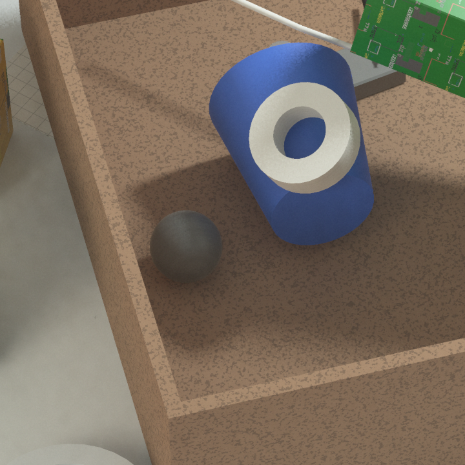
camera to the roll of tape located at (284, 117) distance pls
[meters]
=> 1.77 m.
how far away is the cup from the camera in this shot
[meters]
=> 1.79 m.
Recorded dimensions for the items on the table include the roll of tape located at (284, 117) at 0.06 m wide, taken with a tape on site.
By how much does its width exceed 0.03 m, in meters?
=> 0.03 m.
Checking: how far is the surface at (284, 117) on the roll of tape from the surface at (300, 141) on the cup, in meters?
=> 0.02 m.
